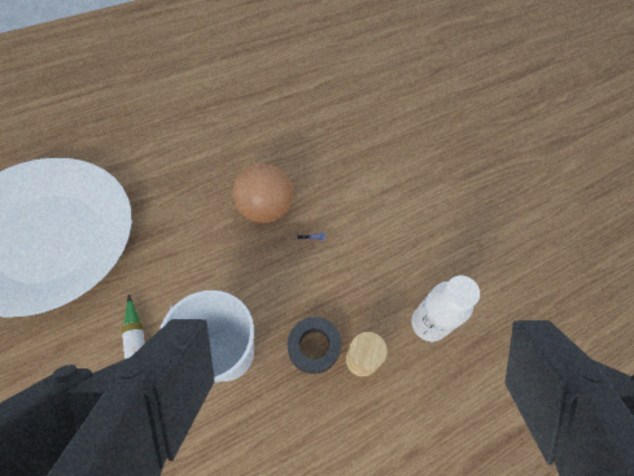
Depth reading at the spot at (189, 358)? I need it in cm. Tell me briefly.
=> Looks like 11.3 centimetres.
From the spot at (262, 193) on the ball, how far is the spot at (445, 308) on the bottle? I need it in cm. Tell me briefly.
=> Looks like 22.5 centimetres.
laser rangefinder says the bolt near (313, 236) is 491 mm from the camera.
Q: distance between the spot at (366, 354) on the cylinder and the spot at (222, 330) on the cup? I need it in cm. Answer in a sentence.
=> I get 15.8 centimetres.
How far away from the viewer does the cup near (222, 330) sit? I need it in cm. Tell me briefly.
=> Depth: 44.3 centimetres.
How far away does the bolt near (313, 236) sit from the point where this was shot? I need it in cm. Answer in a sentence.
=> That's 49.1 centimetres.
